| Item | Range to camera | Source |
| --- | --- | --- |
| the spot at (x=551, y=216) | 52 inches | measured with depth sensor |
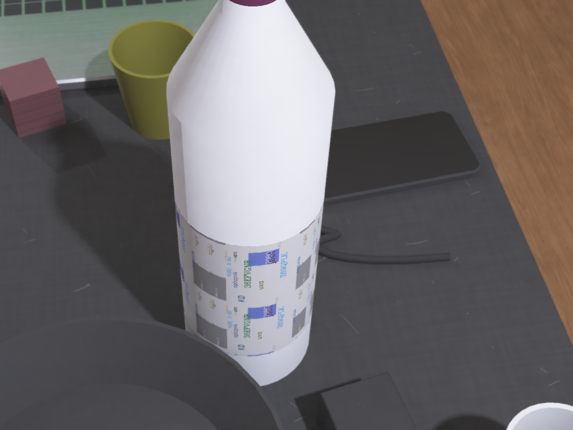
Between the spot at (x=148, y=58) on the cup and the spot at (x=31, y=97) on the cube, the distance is 3 inches.
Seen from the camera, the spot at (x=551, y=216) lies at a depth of 52 inches.
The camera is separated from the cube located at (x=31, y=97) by 25 inches.
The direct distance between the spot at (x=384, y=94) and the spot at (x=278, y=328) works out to 11 inches.
